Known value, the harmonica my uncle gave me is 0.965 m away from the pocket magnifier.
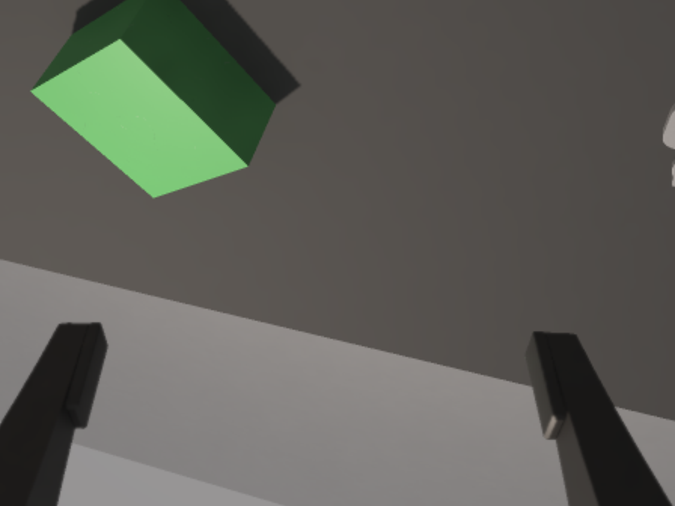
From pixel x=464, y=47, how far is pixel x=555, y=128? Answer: I'd say 0.051 m.
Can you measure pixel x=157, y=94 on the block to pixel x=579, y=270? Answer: 0.212 m
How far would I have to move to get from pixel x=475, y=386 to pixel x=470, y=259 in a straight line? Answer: Around 2.236 m.
